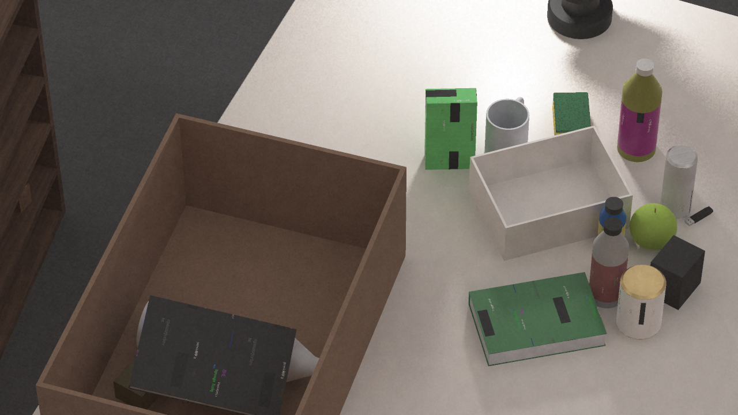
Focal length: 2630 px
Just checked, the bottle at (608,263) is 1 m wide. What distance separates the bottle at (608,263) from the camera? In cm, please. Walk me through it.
1 m can't be right, so I'll go by the picture.
Real size ≈ 5.7 cm
Endpoints: (591, 261), (626, 264)
Apparent size = √((626 − 591)² + (264 − 261)²) = 35 px
Depth = focal length × real size / apparent size = 2630 × 5.7 / 35 = 428.3 cm
